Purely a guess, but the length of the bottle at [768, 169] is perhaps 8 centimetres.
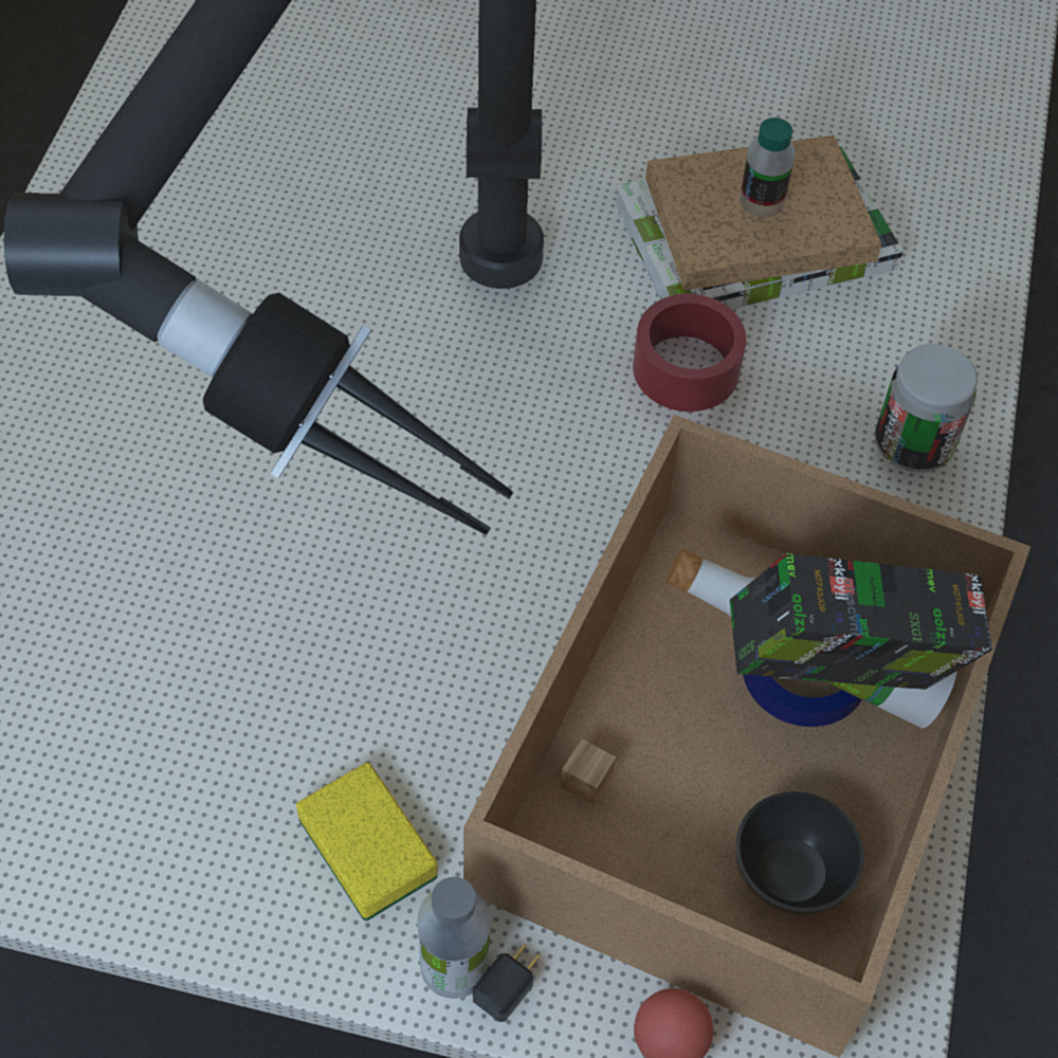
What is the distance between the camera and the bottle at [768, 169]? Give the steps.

Actual size ~ 9.6 cm
Edges: (758, 216), (778, 118)
Size in pixels = sqrt((778 - 758)**2 + (216 - 118)**2) = 100 px
Focal length ~ 1790 px
Depth = focal length * actual size / size in pixels = 1790 * 9.6 / 100 = 171.8 cm
